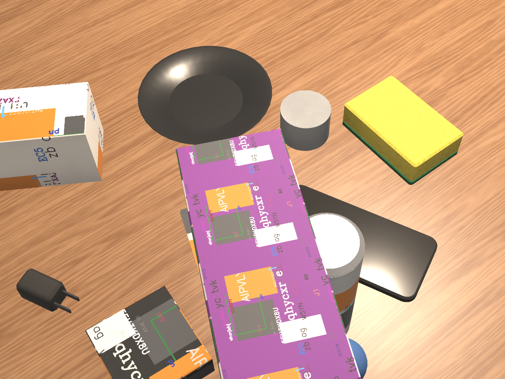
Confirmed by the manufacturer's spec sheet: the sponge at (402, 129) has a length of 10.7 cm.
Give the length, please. 10.7 cm
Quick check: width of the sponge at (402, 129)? 7.2 cm
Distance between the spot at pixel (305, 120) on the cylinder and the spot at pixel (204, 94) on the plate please 12.9 cm
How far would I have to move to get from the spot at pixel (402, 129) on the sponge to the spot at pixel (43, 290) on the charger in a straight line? 36.7 cm
